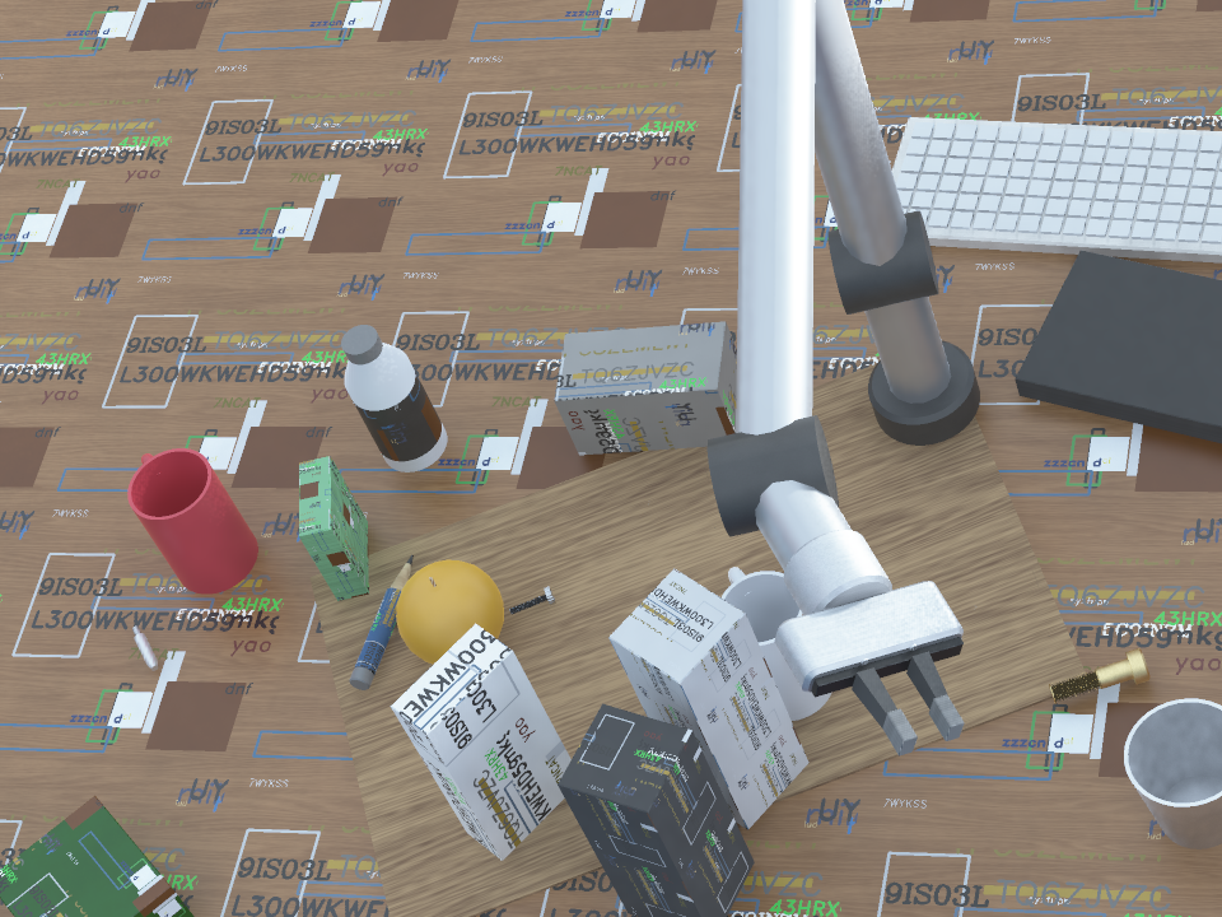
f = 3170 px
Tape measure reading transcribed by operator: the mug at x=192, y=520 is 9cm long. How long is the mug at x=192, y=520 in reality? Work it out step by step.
True size ≈ 9.0 cm (given)
Answer: 9.0 cm
